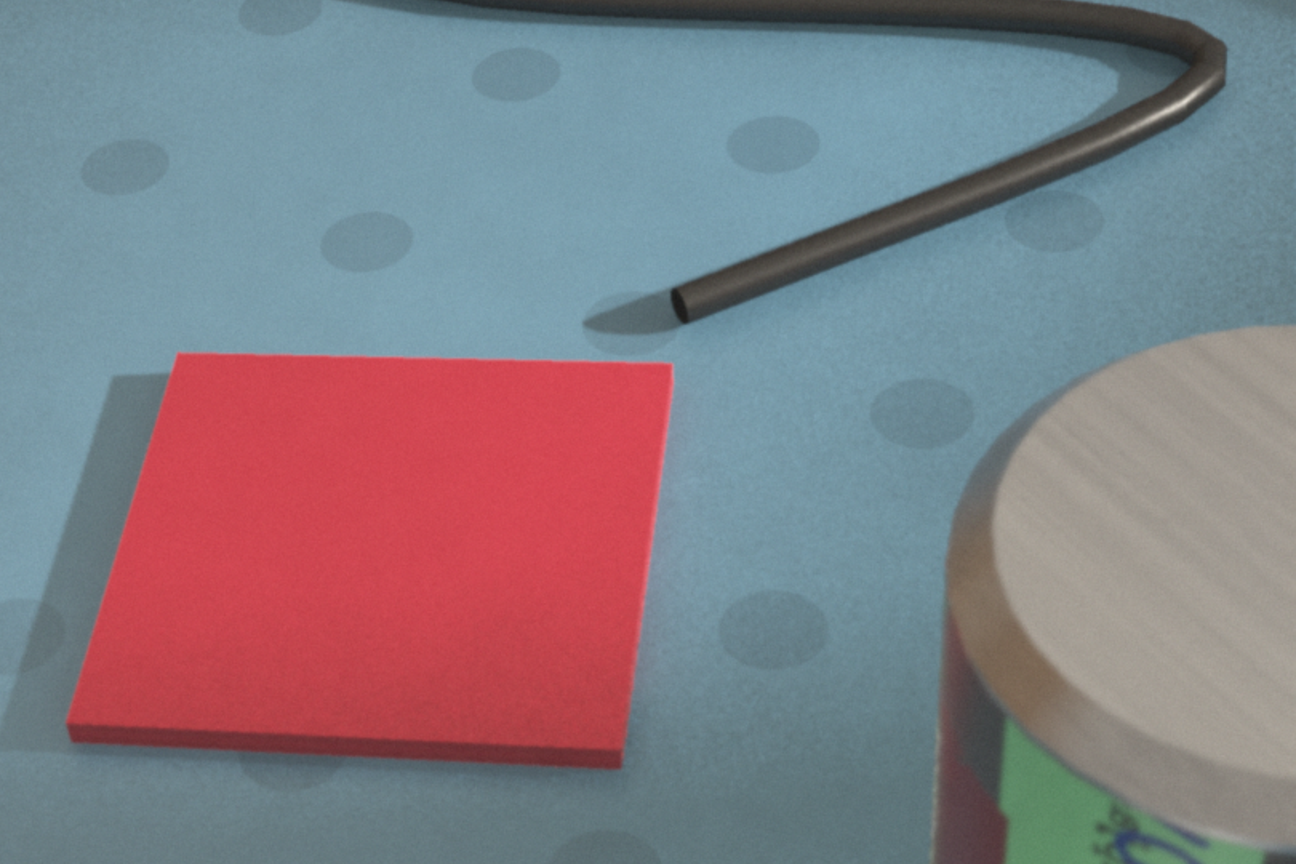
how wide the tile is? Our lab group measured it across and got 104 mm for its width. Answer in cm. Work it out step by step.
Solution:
True size ≈ 10.4 cm (given)
No estimate is needed, so the answer is 10.4 cm.
